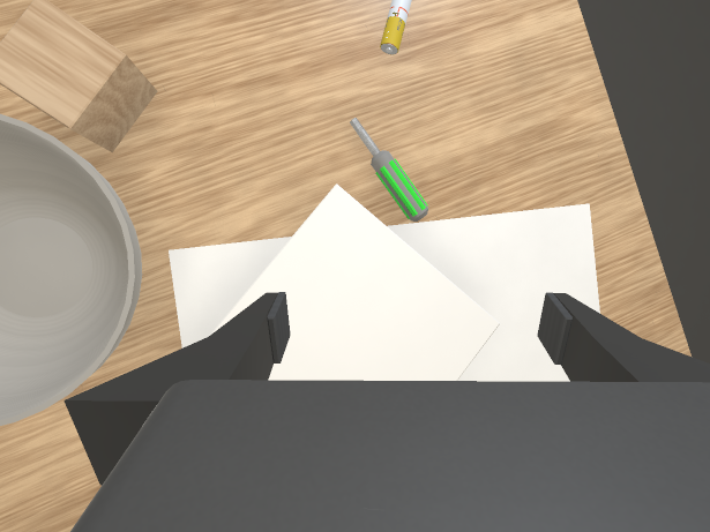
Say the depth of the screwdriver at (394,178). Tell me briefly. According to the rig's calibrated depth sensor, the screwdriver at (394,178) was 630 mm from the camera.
I'll go with the given 630 mm.
